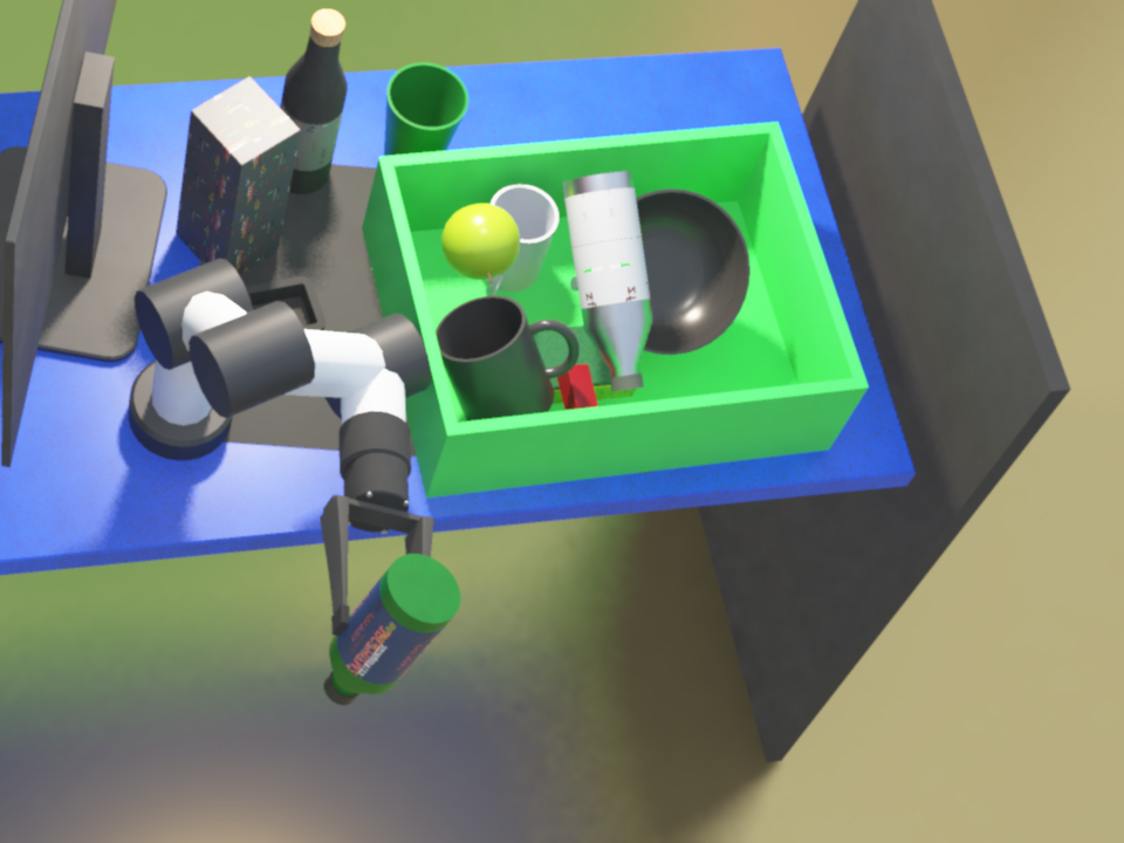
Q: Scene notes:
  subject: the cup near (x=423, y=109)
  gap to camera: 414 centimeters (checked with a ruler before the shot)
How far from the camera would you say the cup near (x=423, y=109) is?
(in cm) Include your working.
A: Distance = 414.0 cm (as stated)
There's nothing to calculate: the depth is 414.0 cm.
